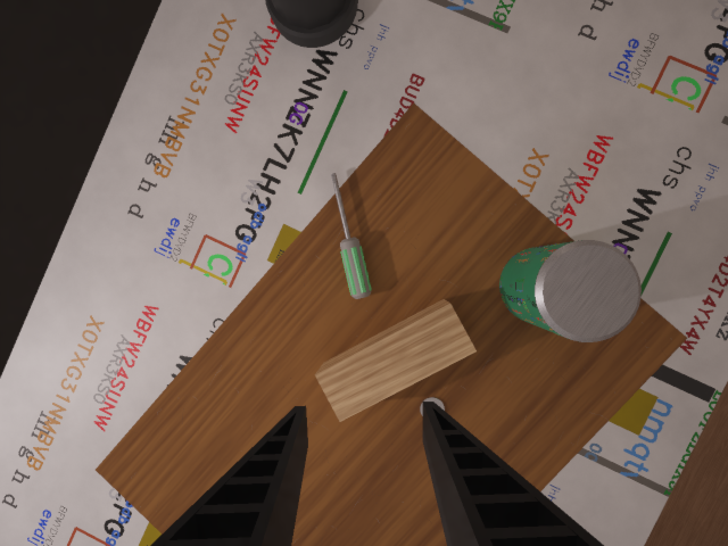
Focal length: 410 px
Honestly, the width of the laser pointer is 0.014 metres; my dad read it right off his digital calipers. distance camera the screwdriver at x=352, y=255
Roughly 0.396 metres.
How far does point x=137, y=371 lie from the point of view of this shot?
0.434 metres from the camera.
